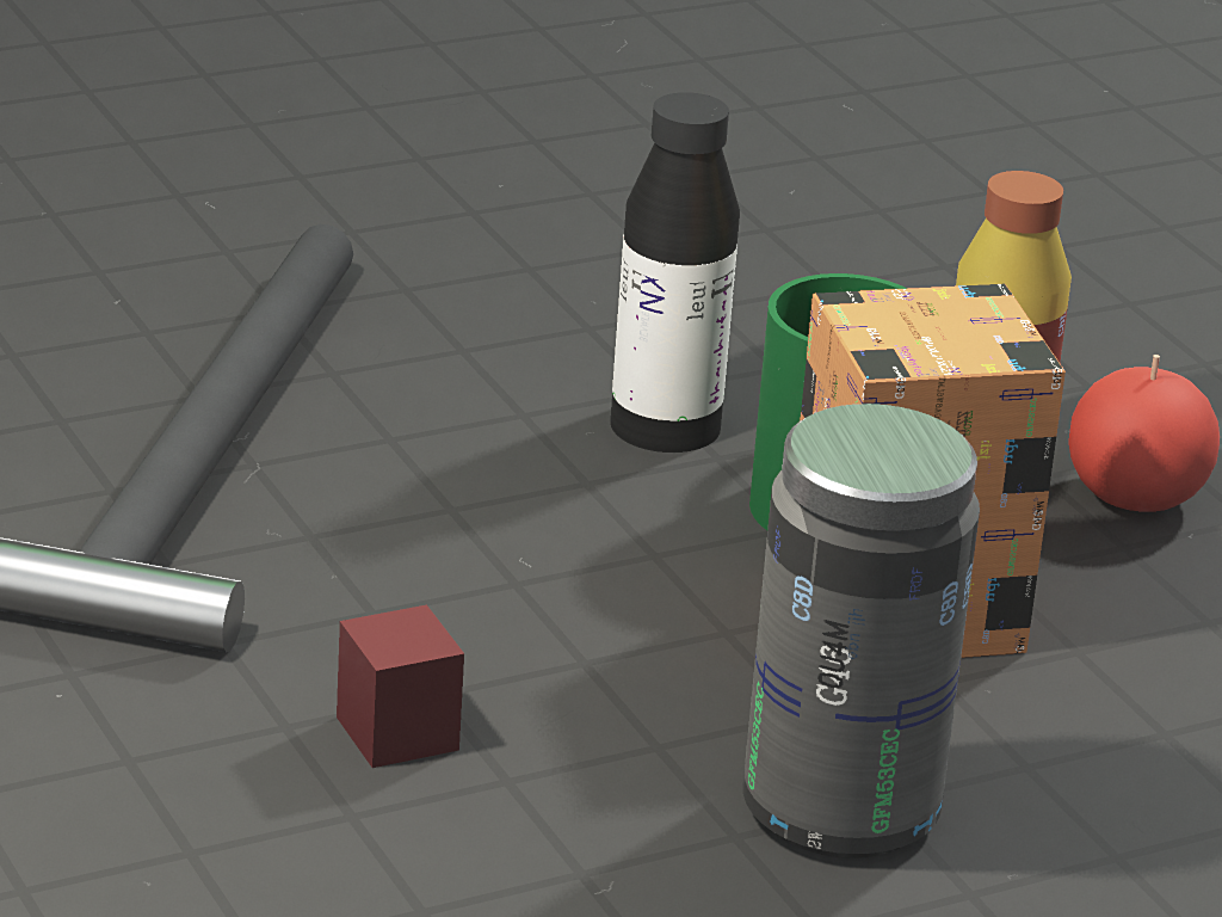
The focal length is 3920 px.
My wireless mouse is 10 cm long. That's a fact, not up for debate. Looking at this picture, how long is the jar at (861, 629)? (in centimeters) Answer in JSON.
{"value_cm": 16}

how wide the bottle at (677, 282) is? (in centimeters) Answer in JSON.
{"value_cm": 4}

